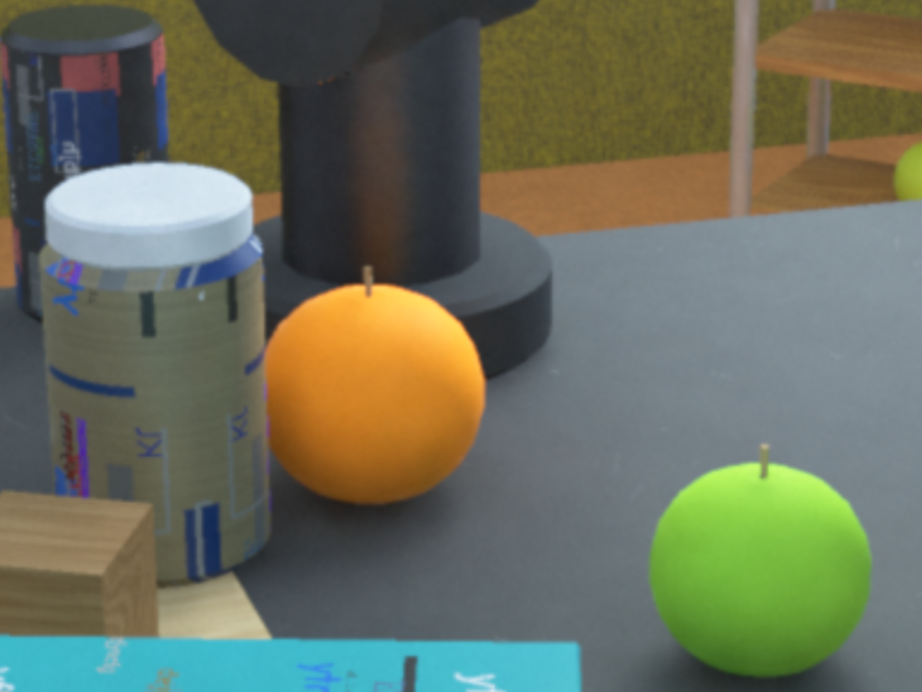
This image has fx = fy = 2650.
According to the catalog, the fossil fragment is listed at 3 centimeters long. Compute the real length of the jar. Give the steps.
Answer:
Distance ≈ 86.3 cm
Edges: (144, 164), (169, 586)
Span in the image = sqrt((169 - 144)^2 + (586 - 164)^2) = 423 px
Actual span = distance * span in the image / focal length = 86.3 * 423 / 2650 = 13.8 cm
